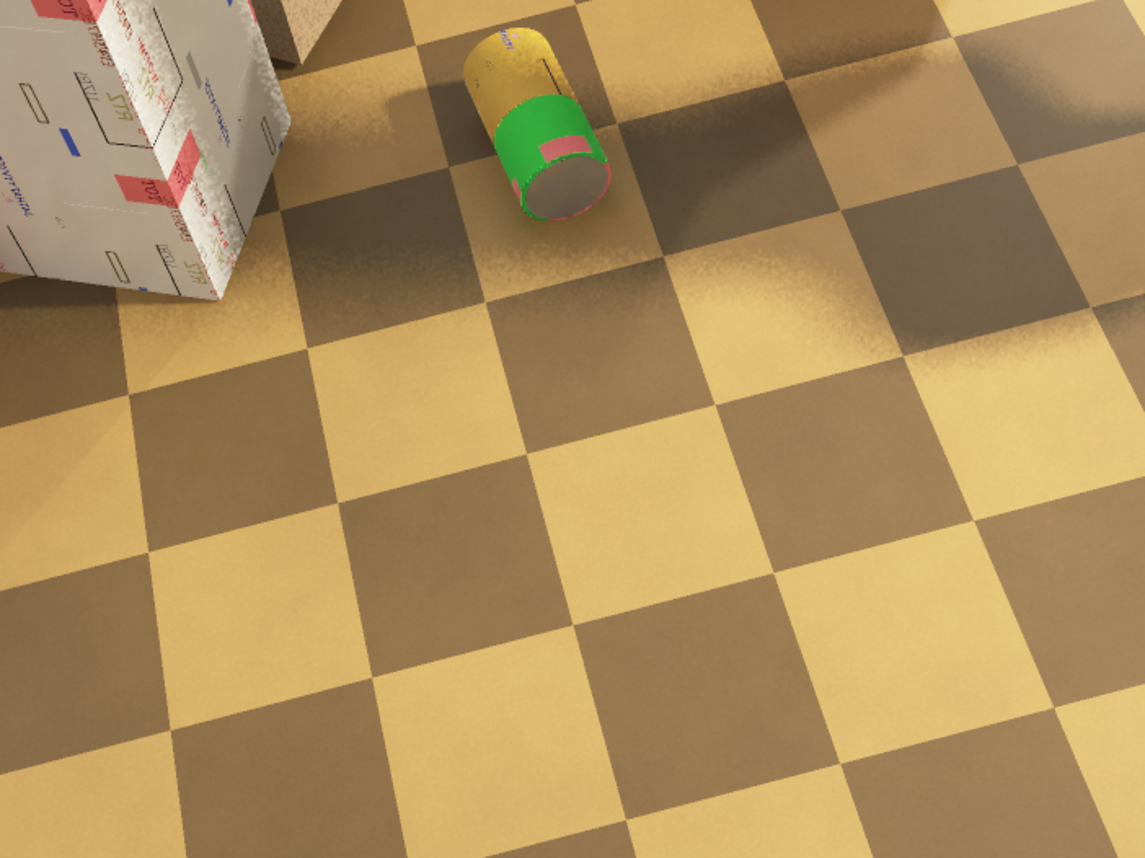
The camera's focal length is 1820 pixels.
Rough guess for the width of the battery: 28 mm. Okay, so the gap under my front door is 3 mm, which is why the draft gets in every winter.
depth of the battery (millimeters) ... 481
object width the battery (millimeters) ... 25
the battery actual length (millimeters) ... 55
